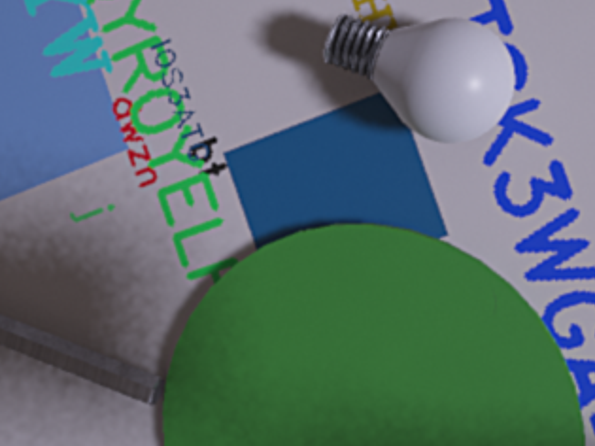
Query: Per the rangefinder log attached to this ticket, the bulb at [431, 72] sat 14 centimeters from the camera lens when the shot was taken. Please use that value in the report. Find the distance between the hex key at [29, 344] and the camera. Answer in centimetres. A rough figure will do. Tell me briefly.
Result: Depth: 19 centimeters.
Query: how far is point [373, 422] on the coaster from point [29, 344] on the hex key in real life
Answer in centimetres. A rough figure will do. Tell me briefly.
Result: 8 centimeters
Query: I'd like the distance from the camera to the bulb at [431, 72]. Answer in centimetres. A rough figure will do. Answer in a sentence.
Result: You said it's 14 centimeters.
